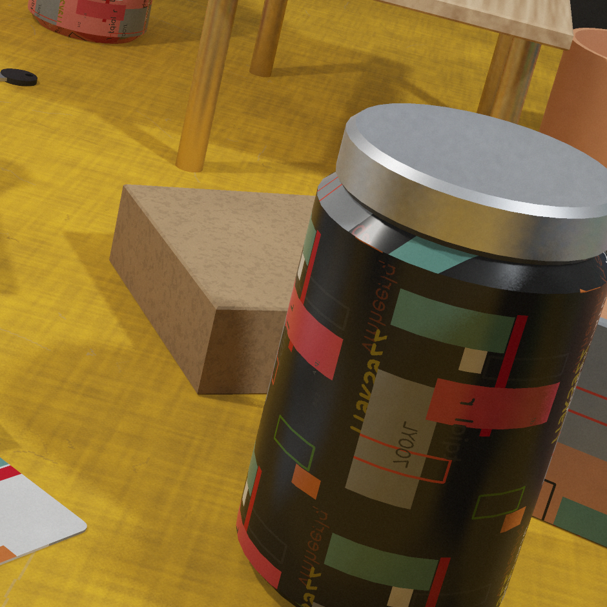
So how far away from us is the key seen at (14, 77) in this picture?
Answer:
I'd estimate 0.738 m.
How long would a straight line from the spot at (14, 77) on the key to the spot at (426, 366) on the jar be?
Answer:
Straight line: 0.447 m.
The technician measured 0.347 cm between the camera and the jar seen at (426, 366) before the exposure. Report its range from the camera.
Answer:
That 0.347 cm doesn't fit this picture. I'd estimate 0.347 m.
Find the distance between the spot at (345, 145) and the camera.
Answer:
0.36 m or so.
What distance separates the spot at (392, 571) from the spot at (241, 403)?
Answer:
Approximately 0.129 m.
